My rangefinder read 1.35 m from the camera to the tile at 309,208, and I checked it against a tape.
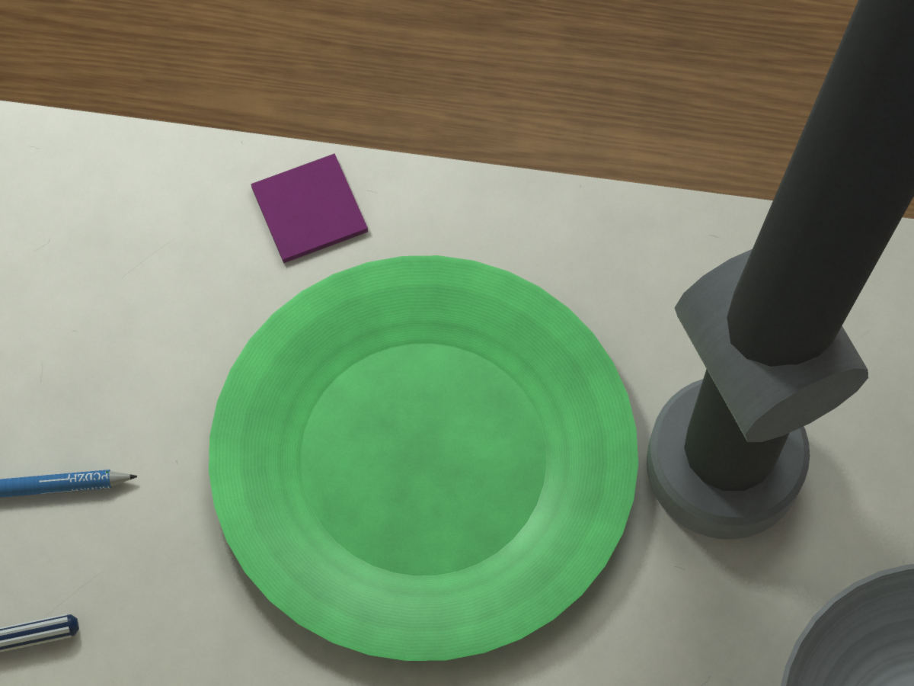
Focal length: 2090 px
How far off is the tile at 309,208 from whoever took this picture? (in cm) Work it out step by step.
Depth = 135.0 cm (from the question)
So the depth is 135.0 cm.
